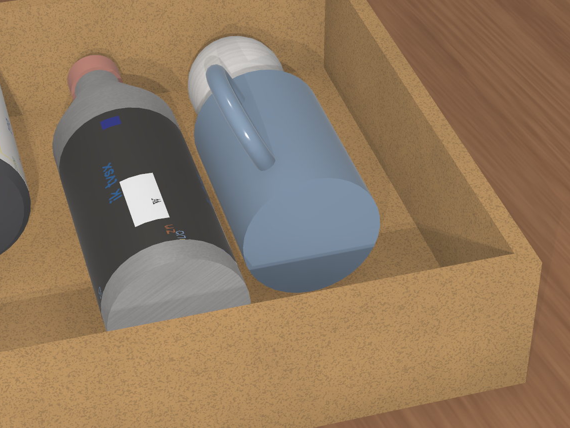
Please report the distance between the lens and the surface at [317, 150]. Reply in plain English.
The range from the camera to the surface at [317, 150] is 29.9 inches.
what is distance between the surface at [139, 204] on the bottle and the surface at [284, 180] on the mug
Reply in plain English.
In the real scene, the surface at [139, 204] on the bottle and the surface at [284, 180] on the mug are separated by 2.8 inches, point to point.
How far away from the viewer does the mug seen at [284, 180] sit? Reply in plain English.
Along the camera's viewing axis, the mug seen at [284, 180] is 29.2 inches out.
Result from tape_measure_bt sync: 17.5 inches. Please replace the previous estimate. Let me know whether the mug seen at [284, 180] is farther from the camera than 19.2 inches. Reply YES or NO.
NO
